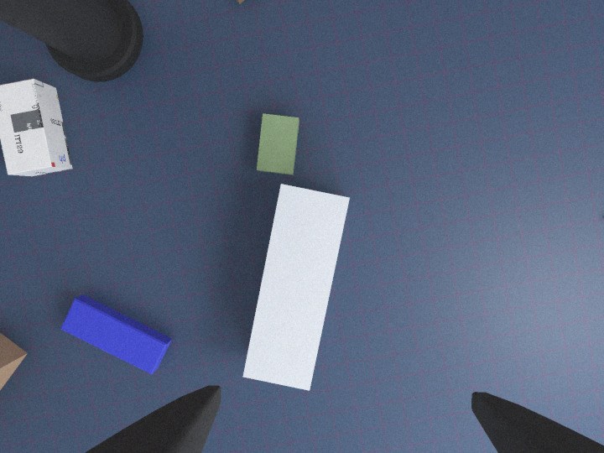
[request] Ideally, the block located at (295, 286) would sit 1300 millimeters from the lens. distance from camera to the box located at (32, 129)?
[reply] 433 millimeters
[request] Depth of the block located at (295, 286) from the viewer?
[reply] 419 millimeters
